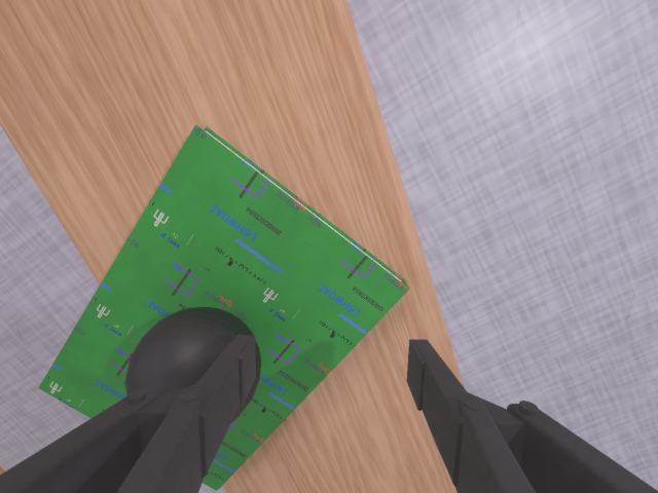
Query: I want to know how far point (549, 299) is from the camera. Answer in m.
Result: 0.202 m
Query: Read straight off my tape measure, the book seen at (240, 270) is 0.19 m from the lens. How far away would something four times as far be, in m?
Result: 0.76 m
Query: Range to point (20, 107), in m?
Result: 0.182 m
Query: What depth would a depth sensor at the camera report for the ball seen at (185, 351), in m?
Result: 0.144 m
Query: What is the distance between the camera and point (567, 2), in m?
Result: 0.156 m
